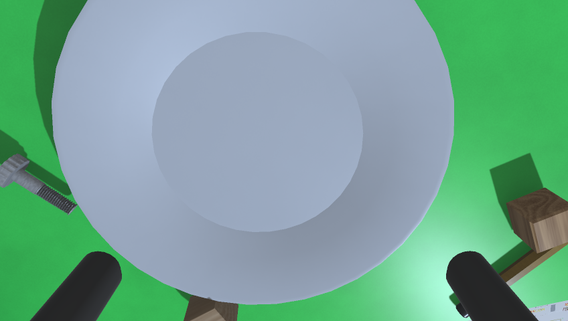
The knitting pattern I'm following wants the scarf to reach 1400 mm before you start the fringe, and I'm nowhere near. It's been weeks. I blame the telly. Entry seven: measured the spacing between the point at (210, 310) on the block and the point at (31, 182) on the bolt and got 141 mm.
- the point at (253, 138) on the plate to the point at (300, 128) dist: 30 mm.
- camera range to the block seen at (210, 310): 249 mm.
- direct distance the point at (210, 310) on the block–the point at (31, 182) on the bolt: 141 mm.
